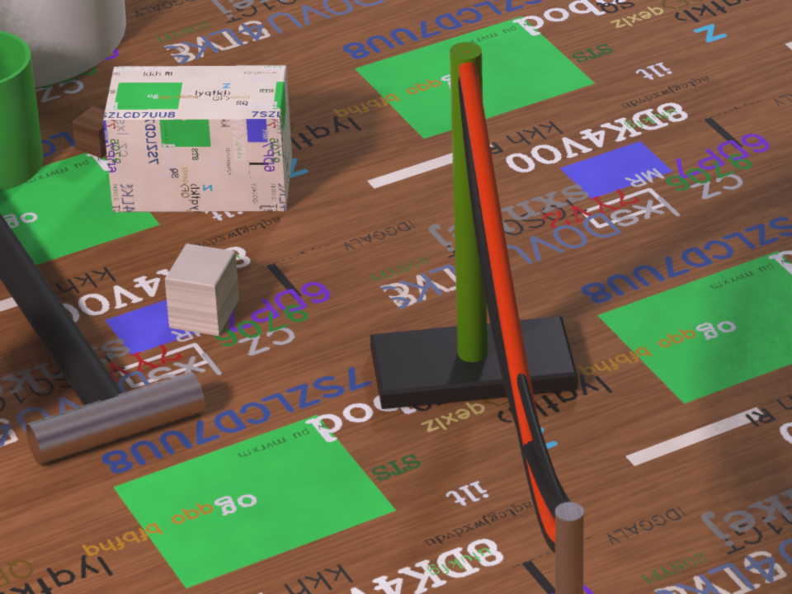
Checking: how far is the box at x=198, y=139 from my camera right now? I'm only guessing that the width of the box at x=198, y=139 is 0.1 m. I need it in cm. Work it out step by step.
Physical size ≈ 12.8 cm
Edge pixels: (106, 139), (290, 138)
Size in pixels = √((290 - 106)² + (139 - 138)²) = 184 px
Focal length ≈ 3180 px
Distance from the camera = focal length × physical size / size in pixels = 3180 × 12.8 / 184 = 221.2 cm
